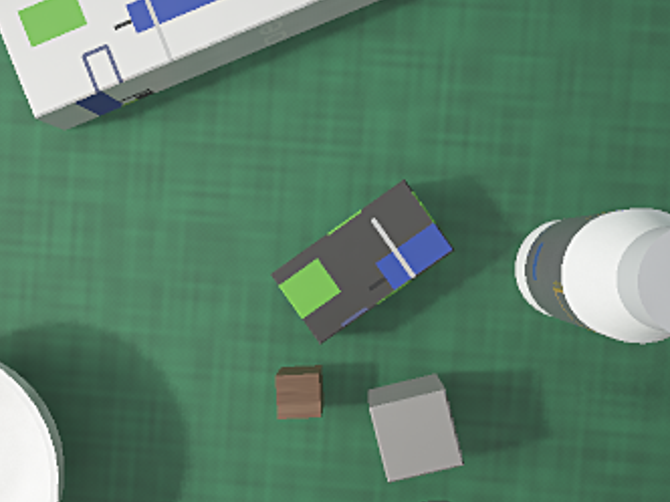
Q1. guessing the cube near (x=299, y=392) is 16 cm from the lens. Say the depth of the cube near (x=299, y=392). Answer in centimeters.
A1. Its depth is about 24 cm.

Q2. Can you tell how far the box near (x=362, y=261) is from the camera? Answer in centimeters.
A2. 23 cm.

